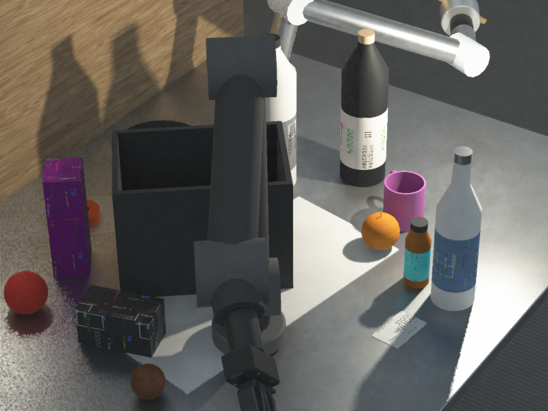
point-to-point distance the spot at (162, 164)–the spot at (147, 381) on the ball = 1.6 feet.
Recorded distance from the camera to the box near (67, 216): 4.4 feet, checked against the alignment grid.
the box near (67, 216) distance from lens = 4.4 feet.
